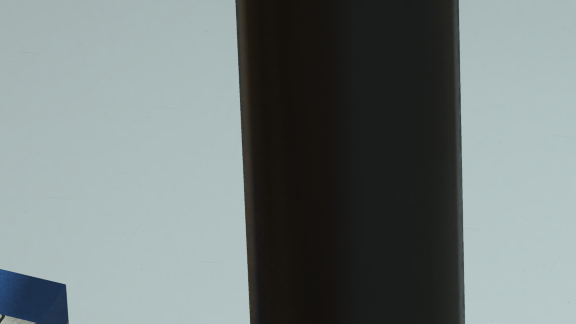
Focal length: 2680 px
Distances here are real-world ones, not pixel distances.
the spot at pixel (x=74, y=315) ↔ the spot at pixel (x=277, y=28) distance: 155.4 centimeters.
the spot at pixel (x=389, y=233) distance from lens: 84.9 centimeters.
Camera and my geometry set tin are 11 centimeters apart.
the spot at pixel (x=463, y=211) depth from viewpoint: 248.4 centimeters.
